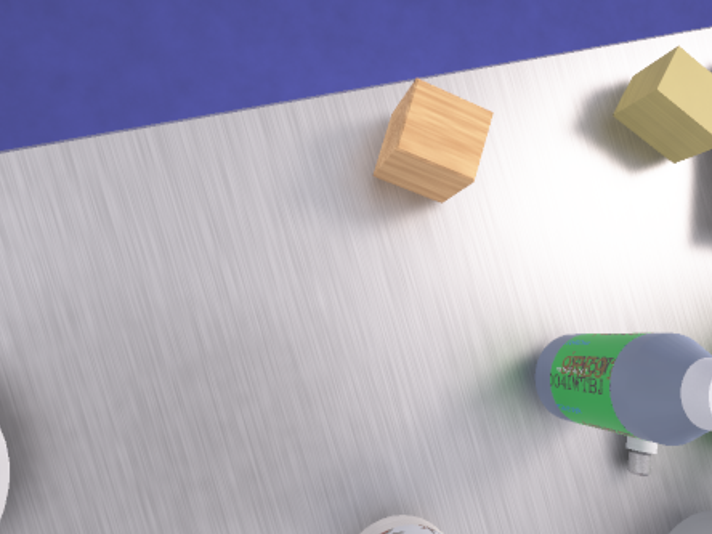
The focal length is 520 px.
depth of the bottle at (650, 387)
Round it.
about 21 centimetres

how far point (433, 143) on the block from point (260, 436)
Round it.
about 16 centimetres

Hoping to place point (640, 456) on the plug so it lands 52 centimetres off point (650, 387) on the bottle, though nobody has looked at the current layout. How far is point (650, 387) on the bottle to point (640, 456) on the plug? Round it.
about 10 centimetres

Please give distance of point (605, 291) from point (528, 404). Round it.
about 9 centimetres

